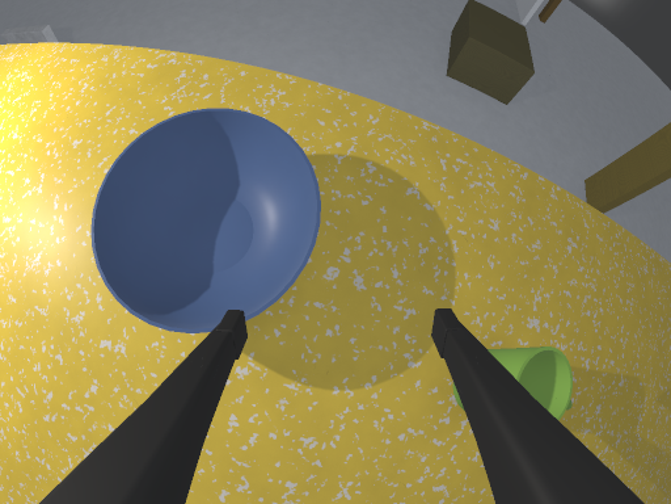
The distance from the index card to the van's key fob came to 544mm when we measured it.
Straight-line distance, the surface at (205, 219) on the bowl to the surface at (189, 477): 258mm.
